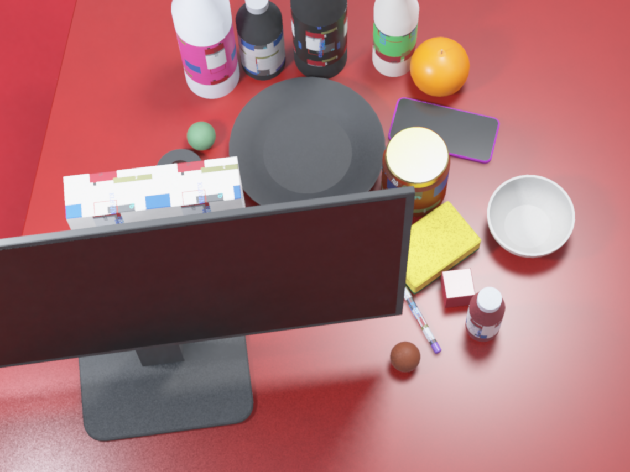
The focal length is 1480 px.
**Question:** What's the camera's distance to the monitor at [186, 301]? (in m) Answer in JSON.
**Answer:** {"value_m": 1.7}

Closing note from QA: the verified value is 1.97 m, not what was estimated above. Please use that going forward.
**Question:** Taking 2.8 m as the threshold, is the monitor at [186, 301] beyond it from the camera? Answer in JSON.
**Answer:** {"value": false}

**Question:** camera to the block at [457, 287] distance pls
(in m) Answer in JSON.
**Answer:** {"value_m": 2.25}

